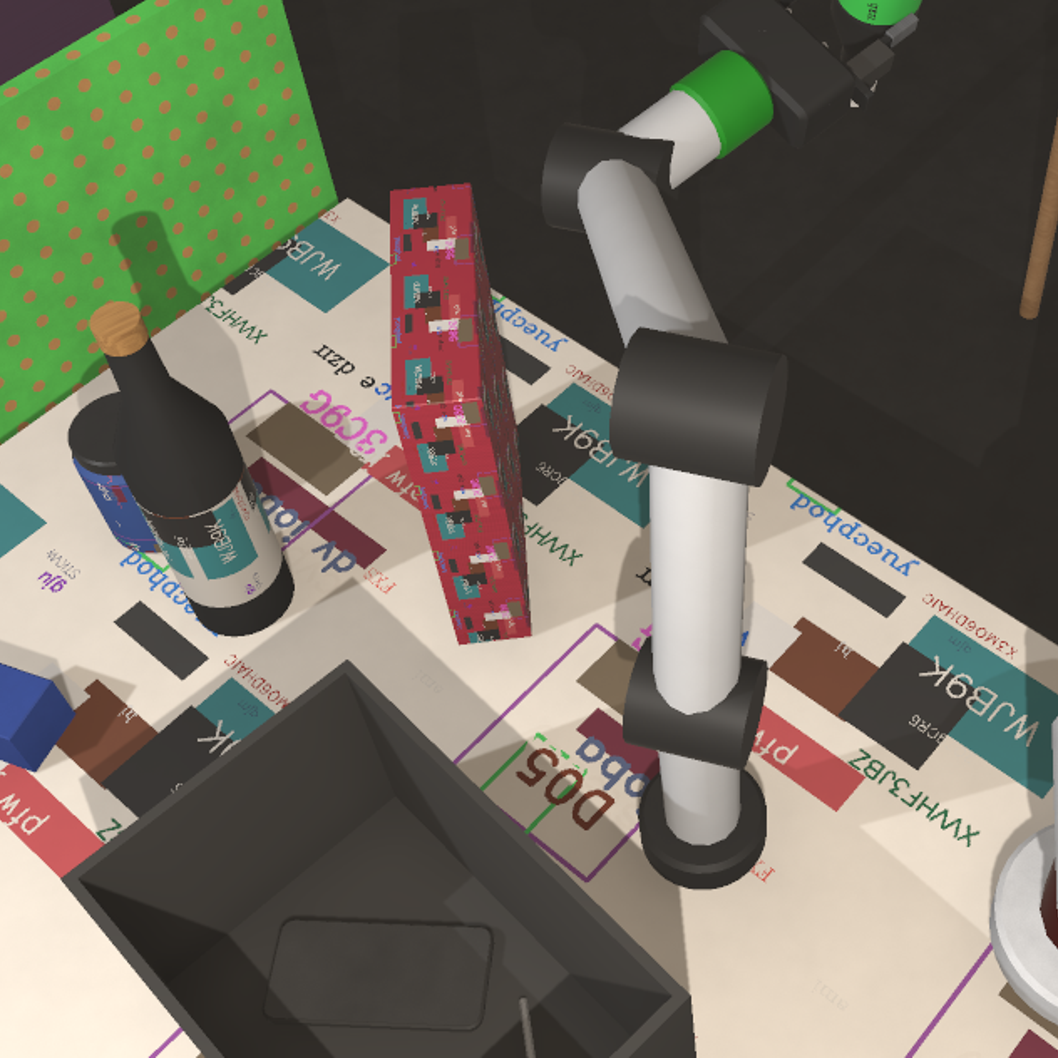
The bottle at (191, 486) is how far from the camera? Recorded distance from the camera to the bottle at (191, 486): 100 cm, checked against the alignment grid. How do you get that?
Distance from the camera = 100.0 cm (your figure)
There's nothing to calculate: the depth is 100.0 cm.
